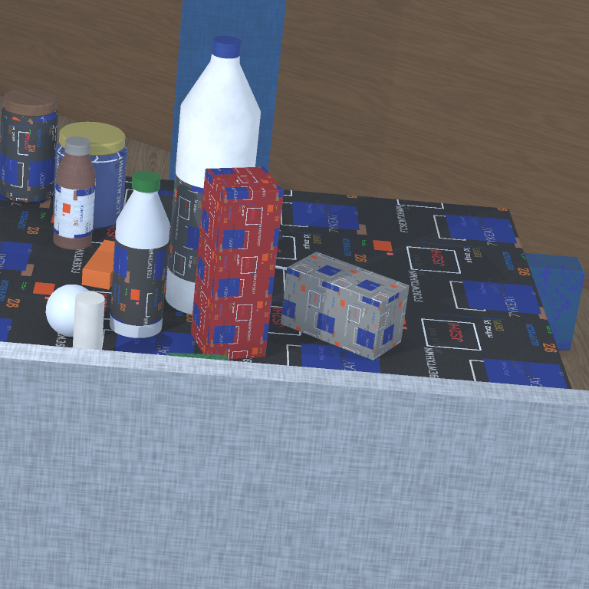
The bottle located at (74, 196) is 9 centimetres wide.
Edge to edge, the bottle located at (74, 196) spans 9 centimetres.
